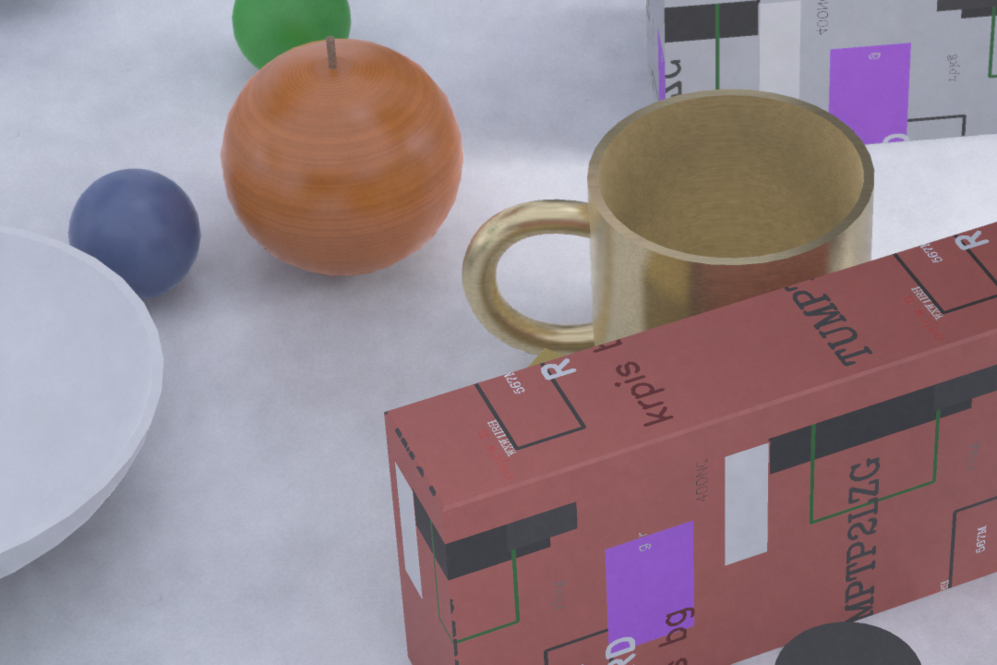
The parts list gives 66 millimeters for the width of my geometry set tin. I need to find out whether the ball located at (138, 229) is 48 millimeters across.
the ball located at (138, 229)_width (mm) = 39
